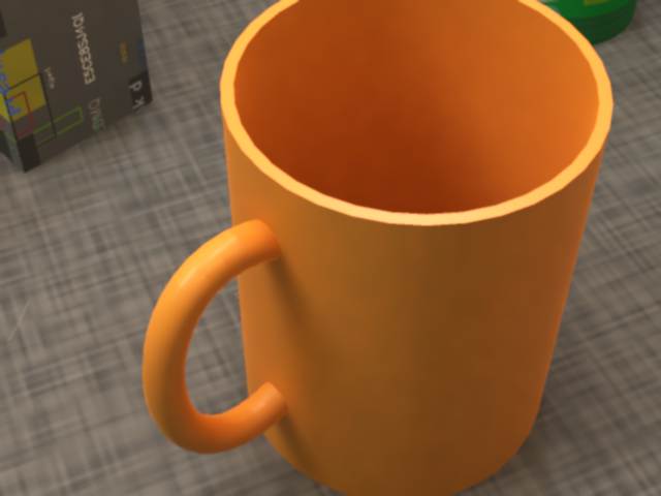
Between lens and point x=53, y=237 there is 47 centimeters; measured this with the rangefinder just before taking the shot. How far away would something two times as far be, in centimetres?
94 centimeters
